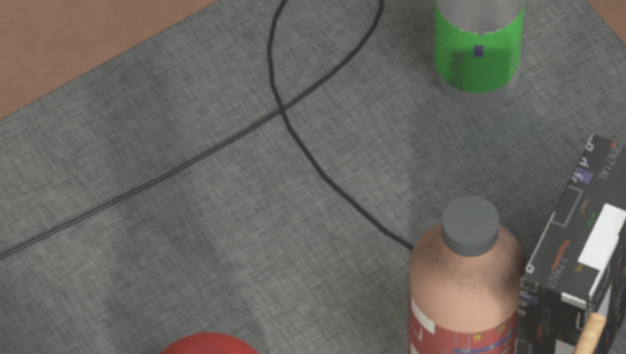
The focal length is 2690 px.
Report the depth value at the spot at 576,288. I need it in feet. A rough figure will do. 5 feet
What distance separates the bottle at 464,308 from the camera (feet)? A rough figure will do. 5 feet
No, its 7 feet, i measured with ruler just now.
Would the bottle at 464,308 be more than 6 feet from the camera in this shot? yes
